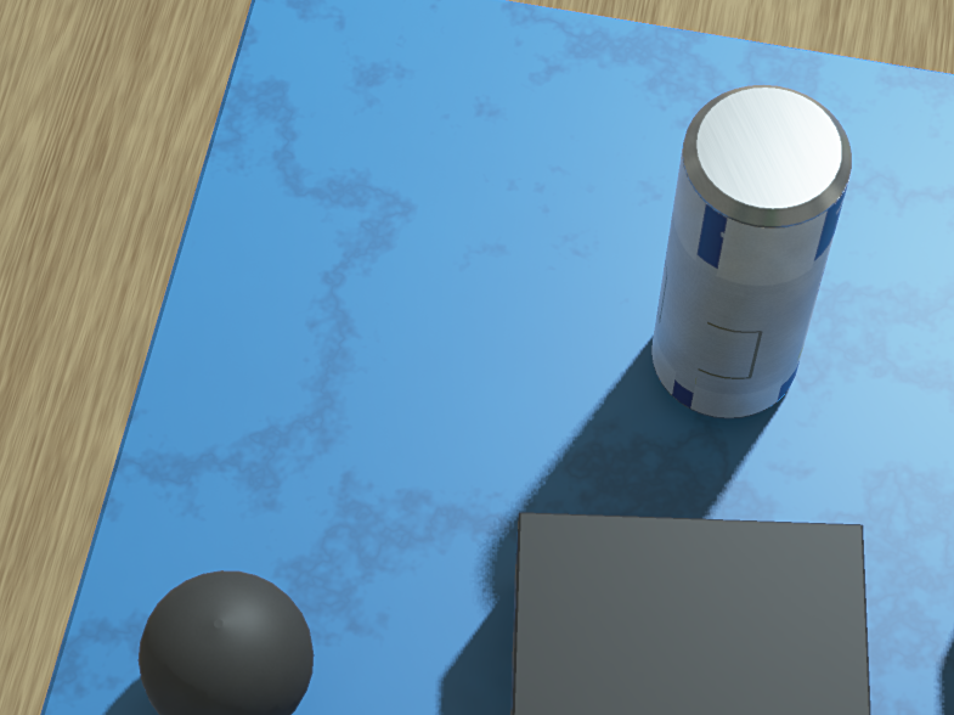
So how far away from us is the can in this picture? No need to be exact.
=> about 0.72m
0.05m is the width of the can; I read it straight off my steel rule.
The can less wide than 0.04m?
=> no
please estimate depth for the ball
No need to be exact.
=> about 0.71m
